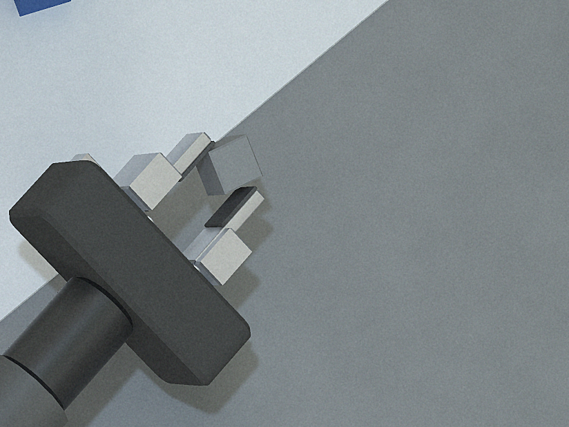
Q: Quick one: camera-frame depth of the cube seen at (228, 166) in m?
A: It's roughly 1.5m from the lens.
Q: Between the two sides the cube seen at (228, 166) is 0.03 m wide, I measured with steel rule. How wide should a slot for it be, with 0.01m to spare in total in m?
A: It works out to 0.04m.
